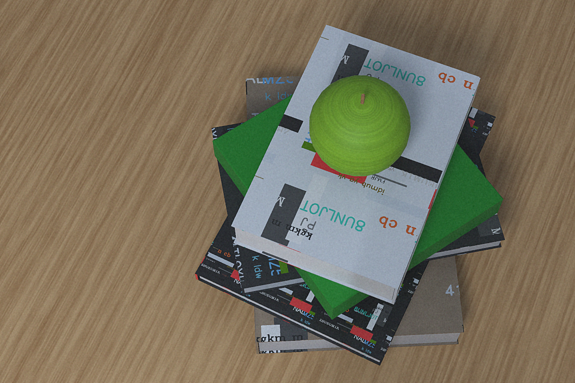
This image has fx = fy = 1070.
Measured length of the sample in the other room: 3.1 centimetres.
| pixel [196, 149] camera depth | 92.4 centimetres |
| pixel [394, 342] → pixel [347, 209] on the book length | 13.8 centimetres |
